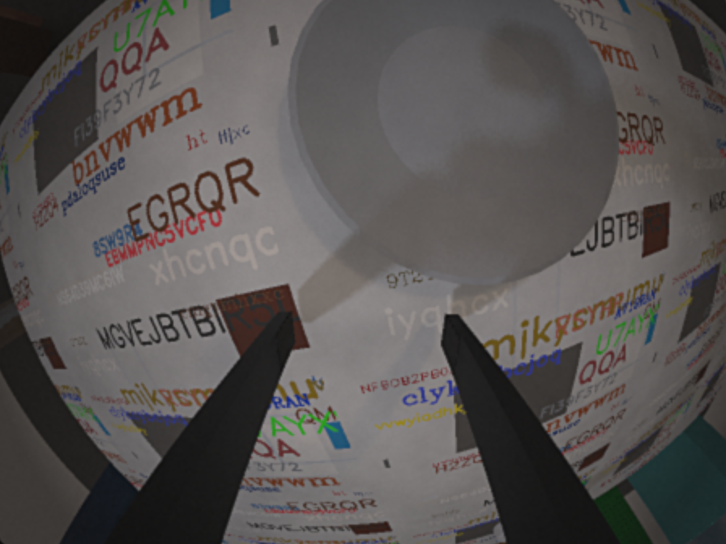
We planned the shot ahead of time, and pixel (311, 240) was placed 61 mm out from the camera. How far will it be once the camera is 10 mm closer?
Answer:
51 mm.
